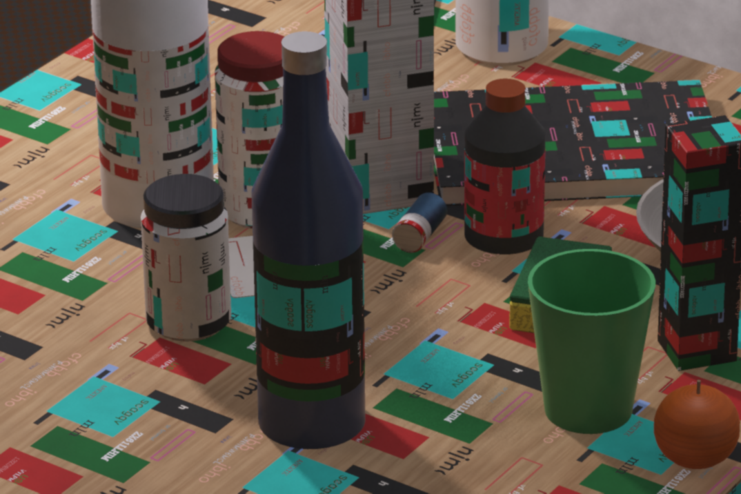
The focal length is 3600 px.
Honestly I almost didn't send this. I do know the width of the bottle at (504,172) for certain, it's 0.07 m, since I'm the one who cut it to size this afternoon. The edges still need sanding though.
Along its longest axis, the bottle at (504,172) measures 0.16 m.
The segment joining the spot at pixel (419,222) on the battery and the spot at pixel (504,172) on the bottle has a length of 0.09 m.
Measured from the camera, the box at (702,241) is 2.96 m away.
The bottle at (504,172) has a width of 0.07 m.
